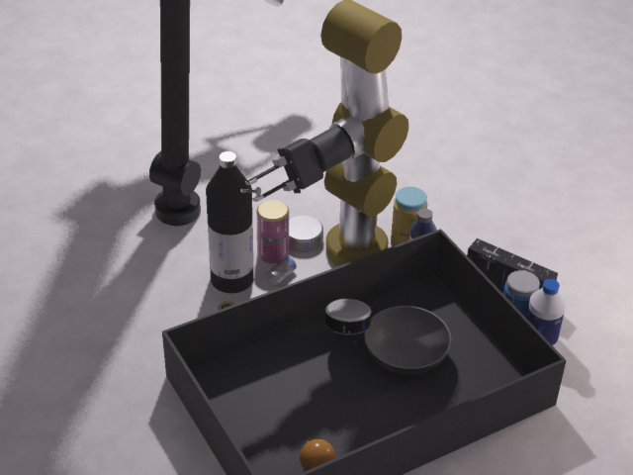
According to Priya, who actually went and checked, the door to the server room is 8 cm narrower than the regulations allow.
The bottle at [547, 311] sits 222 cm from the camera.
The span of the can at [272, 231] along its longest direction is 13 cm.
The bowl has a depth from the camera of 229 cm.
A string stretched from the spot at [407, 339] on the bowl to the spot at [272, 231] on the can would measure 35 cm.
